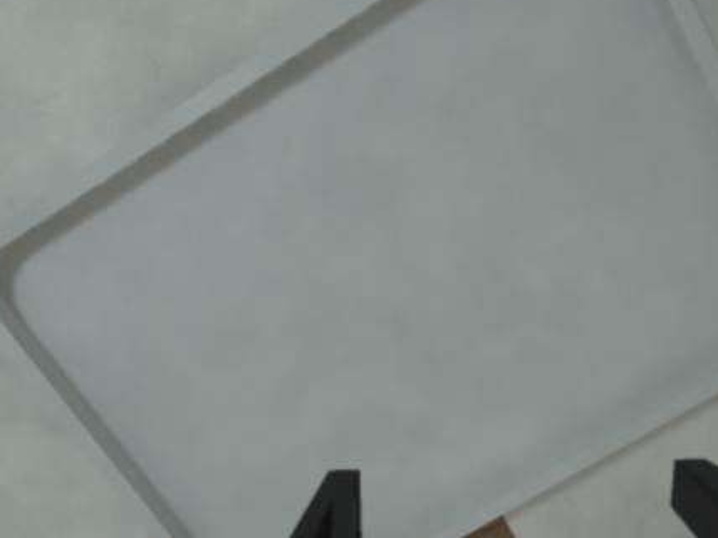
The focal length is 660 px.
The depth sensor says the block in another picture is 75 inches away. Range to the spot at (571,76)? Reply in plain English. 9.4 inches from the camera.
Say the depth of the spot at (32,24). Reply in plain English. I'd say 9.2 inches.
